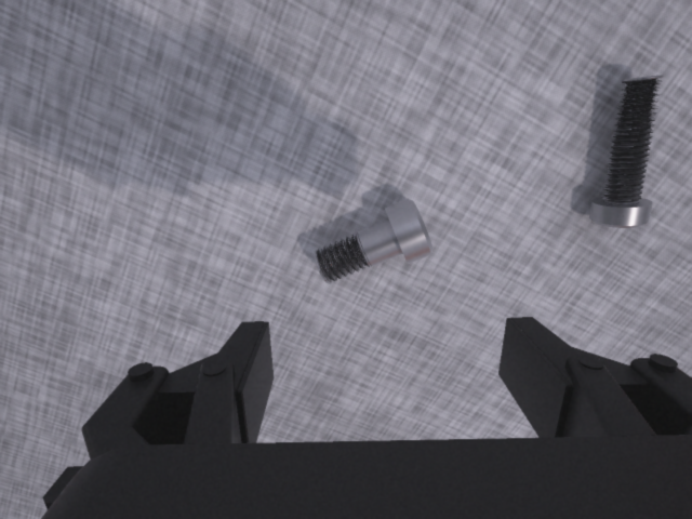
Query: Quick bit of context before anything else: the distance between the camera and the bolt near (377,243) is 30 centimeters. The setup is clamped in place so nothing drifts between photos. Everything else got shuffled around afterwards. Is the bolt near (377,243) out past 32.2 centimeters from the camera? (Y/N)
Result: N.
